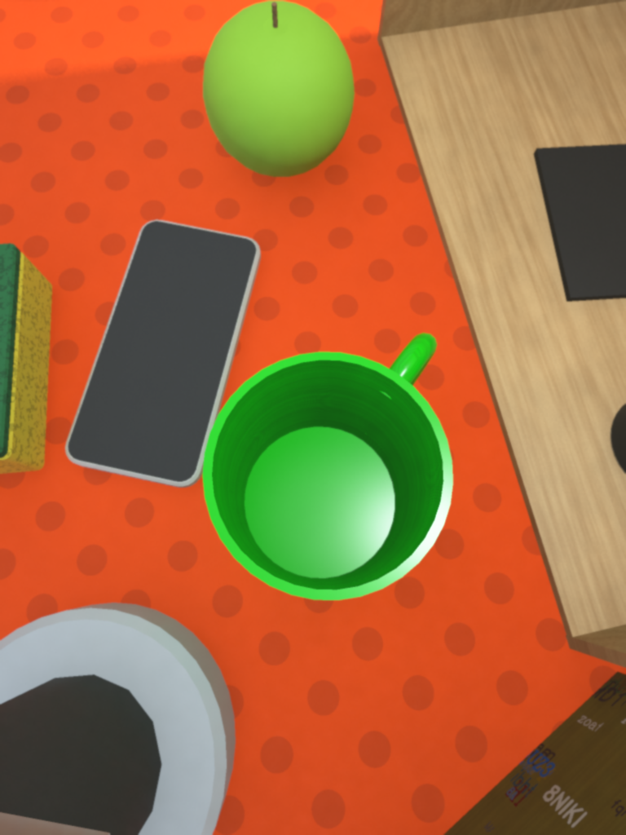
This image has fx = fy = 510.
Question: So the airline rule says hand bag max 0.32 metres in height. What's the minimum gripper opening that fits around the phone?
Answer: 0.07 metres

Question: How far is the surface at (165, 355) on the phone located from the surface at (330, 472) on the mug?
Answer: 0.106 metres

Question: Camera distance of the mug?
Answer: 0.259 metres

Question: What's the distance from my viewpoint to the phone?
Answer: 0.27 metres

